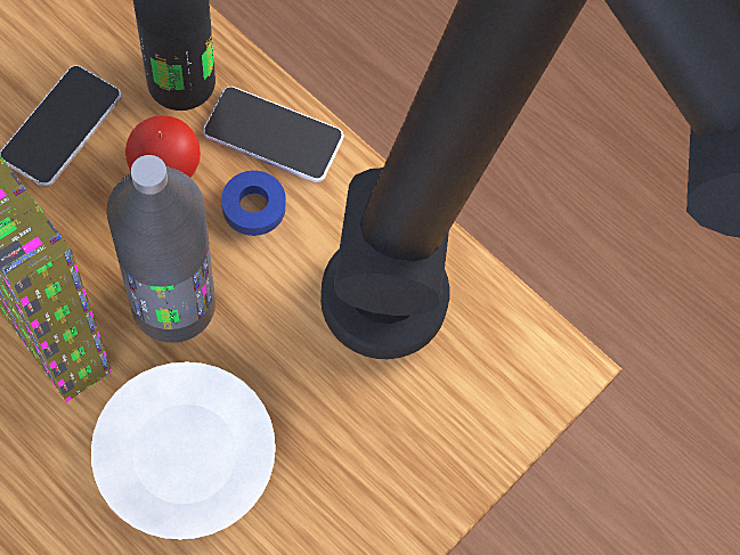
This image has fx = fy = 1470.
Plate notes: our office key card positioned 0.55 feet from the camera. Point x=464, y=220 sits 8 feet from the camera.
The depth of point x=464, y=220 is 8 feet.
